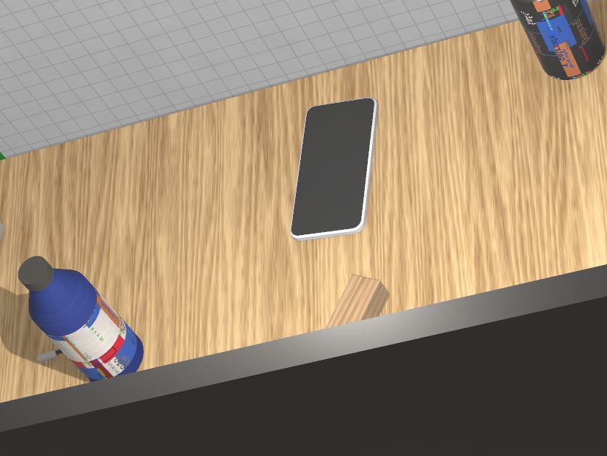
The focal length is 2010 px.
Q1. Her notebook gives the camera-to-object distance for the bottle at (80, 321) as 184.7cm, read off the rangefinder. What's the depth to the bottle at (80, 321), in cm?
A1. 184.7cm.

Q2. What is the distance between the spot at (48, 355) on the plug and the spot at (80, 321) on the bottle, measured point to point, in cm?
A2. 14cm.

